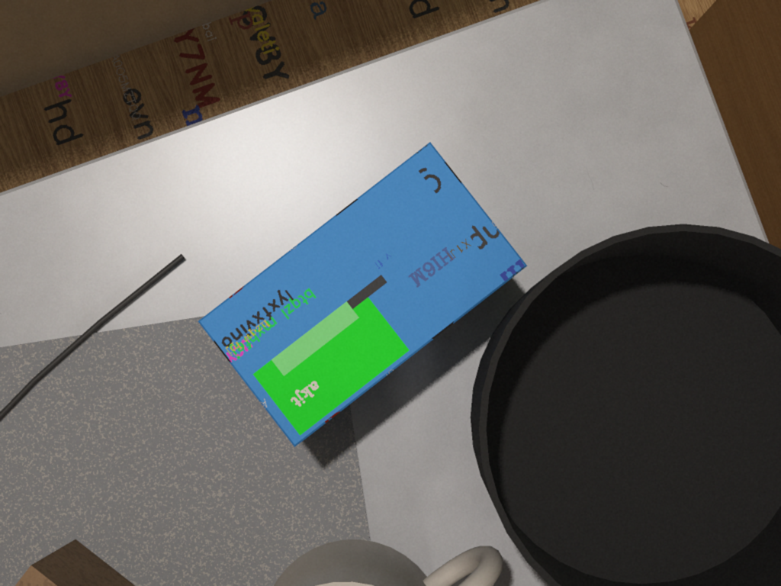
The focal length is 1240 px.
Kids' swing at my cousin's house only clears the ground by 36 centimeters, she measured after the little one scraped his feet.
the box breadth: 6.8 centimeters
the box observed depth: 53.5 centimeters
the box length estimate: 12.6 centimeters
